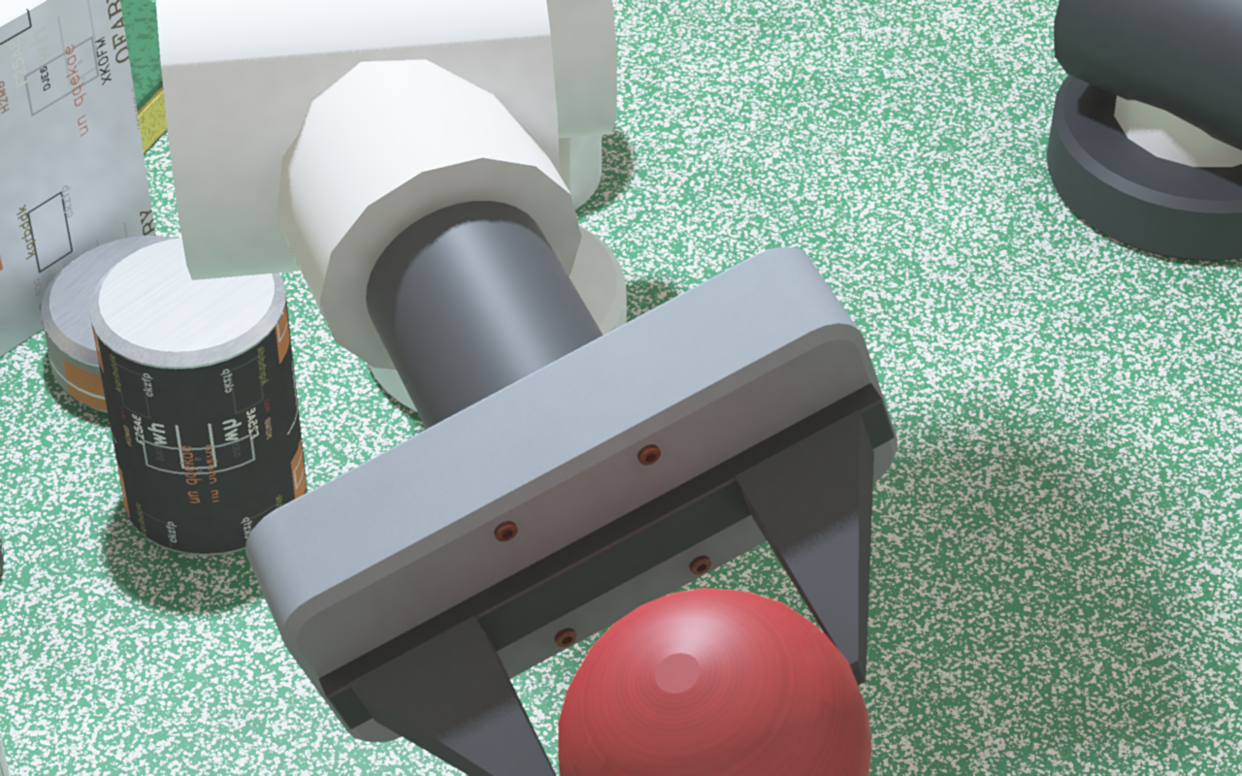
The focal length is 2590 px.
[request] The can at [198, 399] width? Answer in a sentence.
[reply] Edge to edge, the can at [198, 399] spans 7.2 centimetres.
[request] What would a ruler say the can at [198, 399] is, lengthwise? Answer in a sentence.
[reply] The true length of the can at [198, 399], not its pixel size, is 12.6 centimetres.
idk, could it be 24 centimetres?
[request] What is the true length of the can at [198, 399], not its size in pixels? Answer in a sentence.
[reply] The span of the can at [198, 399] along its longest direction is 12.6 centimetres.
